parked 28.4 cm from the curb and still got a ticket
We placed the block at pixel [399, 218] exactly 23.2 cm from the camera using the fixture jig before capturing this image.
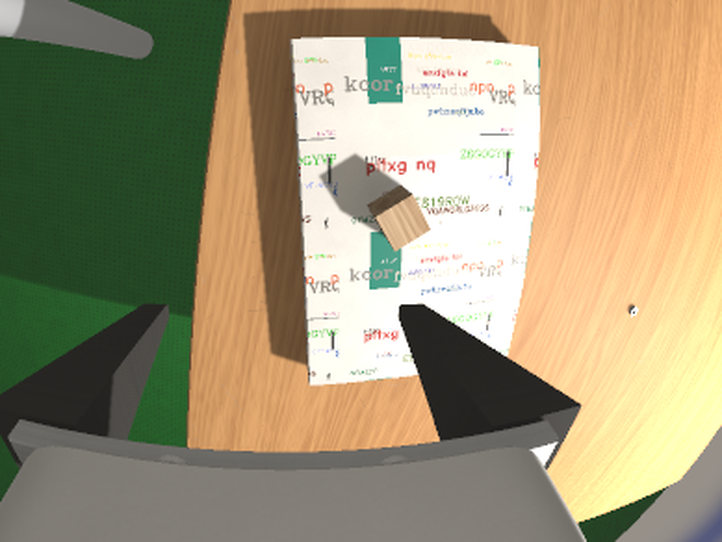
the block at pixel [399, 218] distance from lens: 23.2 cm
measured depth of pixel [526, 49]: 22.7 cm
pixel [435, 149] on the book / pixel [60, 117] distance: 126.7 cm
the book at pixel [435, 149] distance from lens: 24.4 cm
